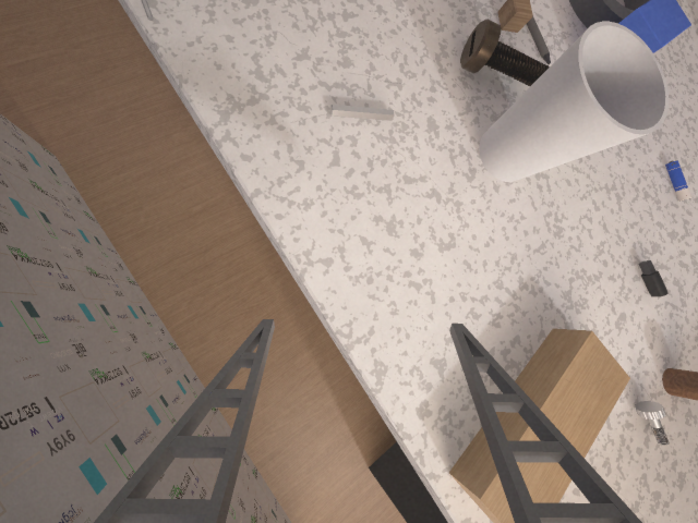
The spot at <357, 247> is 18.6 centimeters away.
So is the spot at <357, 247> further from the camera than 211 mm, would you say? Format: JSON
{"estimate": false}
